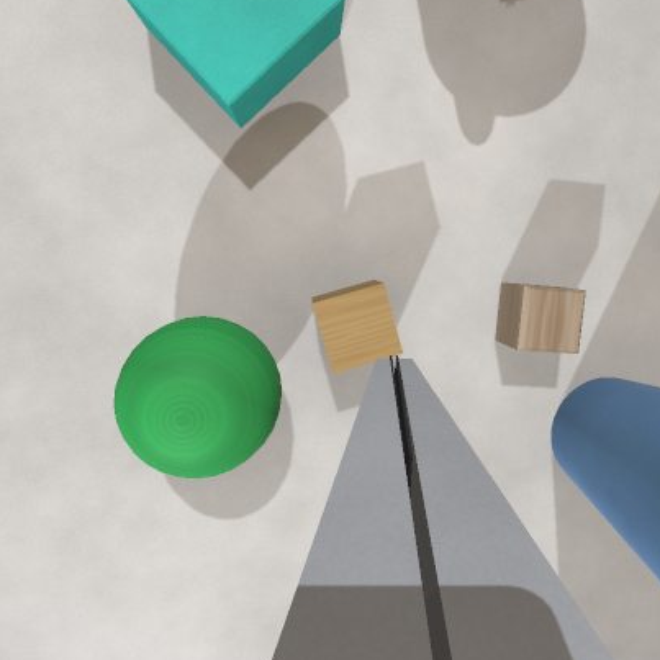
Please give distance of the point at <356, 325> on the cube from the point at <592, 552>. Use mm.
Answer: About 165 millimeters.
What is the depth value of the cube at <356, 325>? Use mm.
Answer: About 182 millimeters.
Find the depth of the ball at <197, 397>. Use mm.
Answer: About 155 millimeters.
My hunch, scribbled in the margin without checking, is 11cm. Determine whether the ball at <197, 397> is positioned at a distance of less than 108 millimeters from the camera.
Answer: No.
